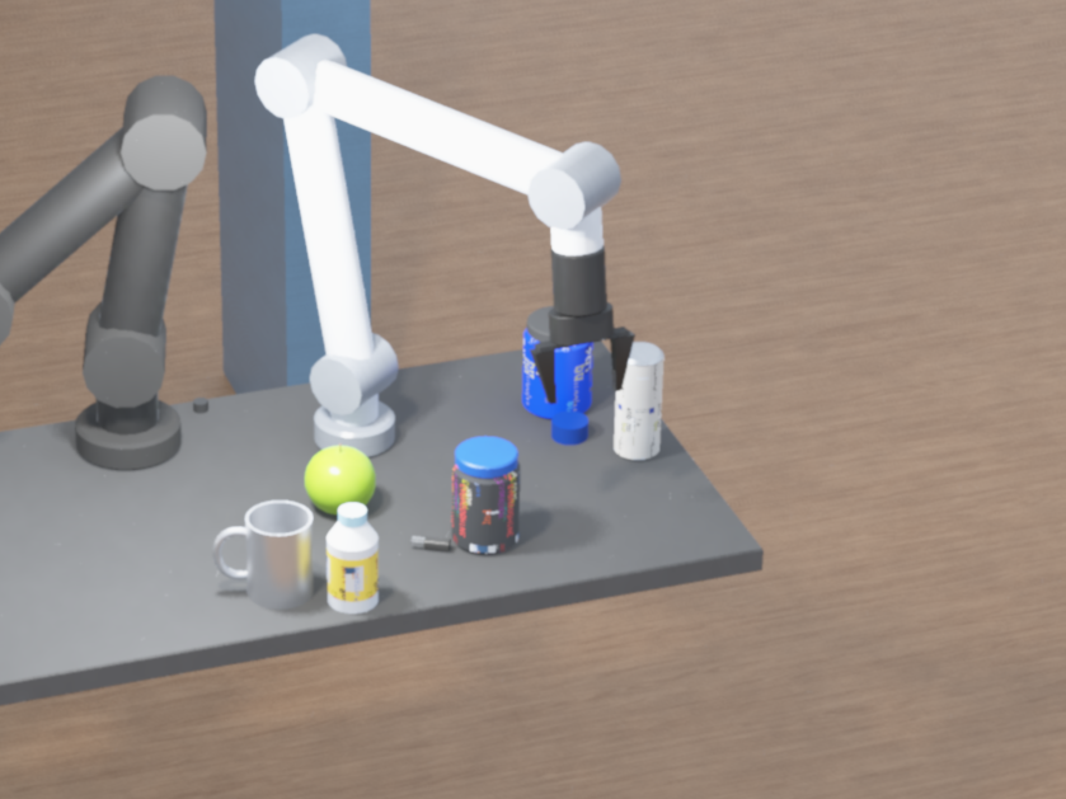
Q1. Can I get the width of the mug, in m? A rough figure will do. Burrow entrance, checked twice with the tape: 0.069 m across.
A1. approx. 0.1 m

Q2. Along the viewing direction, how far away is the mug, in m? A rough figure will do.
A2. approx. 4.1 m

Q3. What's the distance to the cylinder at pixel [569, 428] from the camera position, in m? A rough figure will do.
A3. approx. 4.4 m

